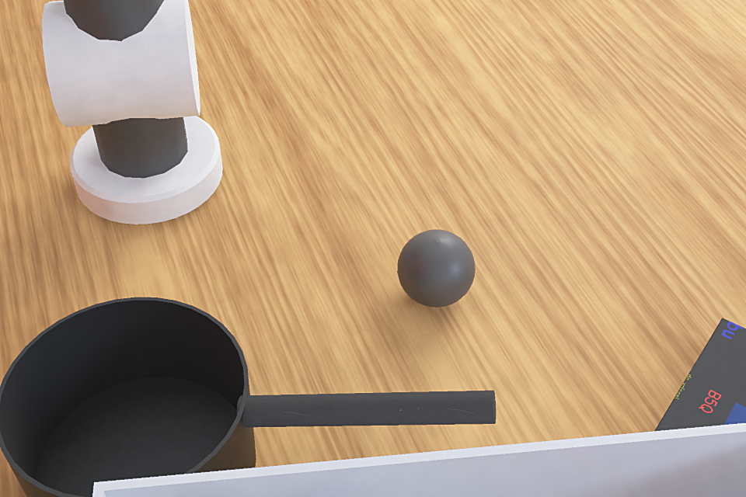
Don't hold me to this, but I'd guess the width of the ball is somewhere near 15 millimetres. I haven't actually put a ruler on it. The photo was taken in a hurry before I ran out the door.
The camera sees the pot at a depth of 759 millimetres.
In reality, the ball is 64 millimetres wide.
